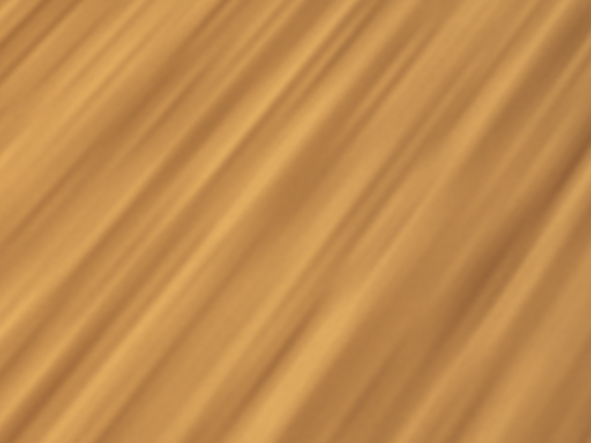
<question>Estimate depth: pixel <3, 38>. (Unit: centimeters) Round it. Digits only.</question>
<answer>20</answer>
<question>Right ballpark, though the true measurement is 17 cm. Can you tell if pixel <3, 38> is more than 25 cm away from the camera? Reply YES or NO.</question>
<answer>NO</answer>
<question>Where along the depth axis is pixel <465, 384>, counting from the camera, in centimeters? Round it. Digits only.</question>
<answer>14</answer>
